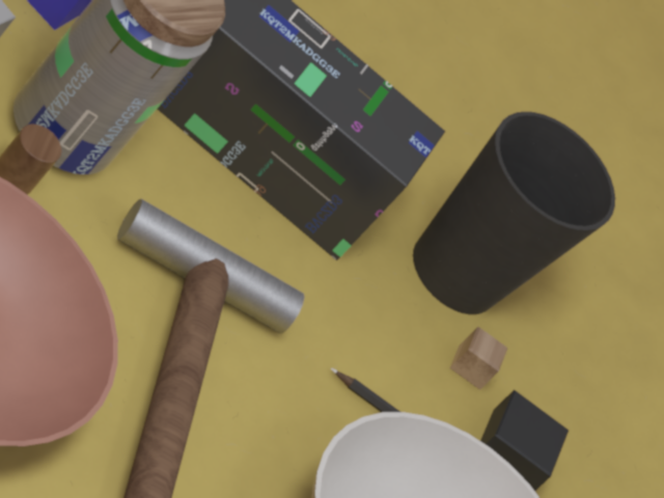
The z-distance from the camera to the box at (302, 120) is 2.1 metres.
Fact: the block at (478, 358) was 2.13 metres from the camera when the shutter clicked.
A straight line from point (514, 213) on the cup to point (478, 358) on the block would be 0.09 metres long.
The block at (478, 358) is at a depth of 2.13 metres.
